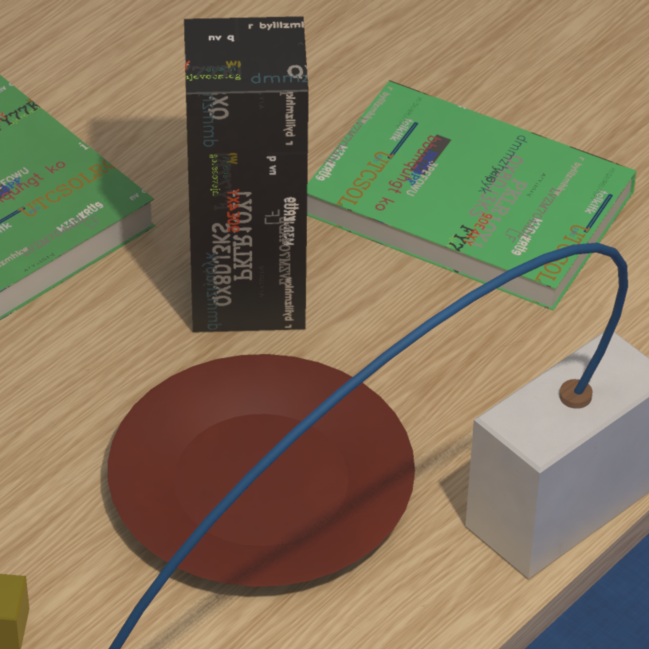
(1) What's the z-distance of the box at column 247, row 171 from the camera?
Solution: ~176 cm
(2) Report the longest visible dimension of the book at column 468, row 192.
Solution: ~19 cm
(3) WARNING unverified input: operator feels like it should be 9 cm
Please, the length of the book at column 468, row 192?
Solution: ~19 cm
